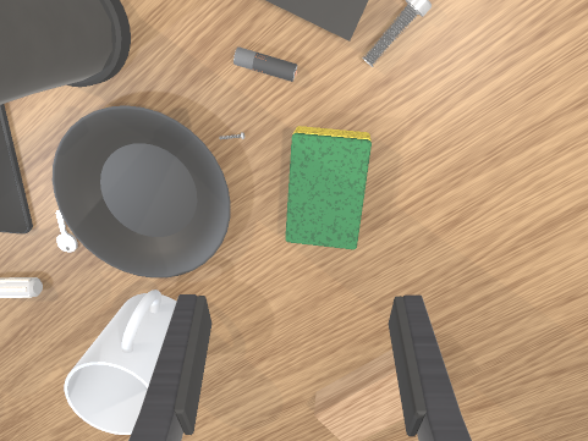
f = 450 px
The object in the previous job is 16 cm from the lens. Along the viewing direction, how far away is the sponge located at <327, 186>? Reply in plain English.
37.6 cm.
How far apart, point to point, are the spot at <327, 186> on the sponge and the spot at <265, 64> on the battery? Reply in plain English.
11 cm
